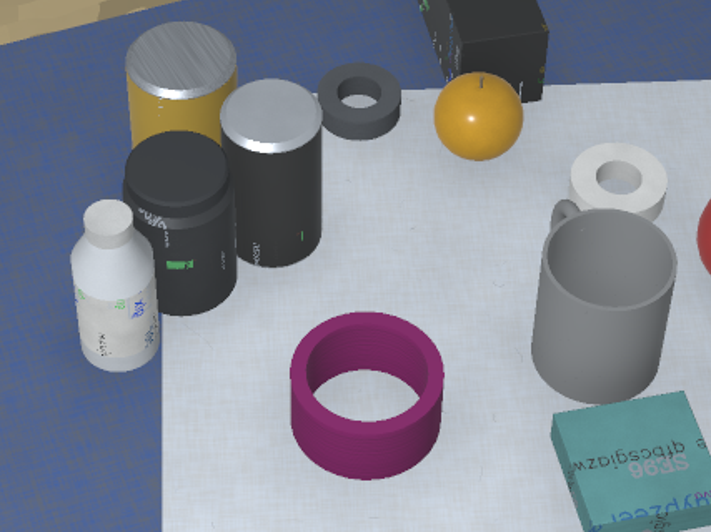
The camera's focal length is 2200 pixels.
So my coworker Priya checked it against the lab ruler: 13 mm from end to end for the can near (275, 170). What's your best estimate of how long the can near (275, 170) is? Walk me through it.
13 mm can't be right, so I'll go by the picture.
Distance ≈ 145.0 cm
Edge pixels: (271, 78), (271, 266)
Size in the image = 266 - 78 = 188 px
True size = distance · size in the image / focal length = 145.0 · 188 / 2200 = 12.4 cm
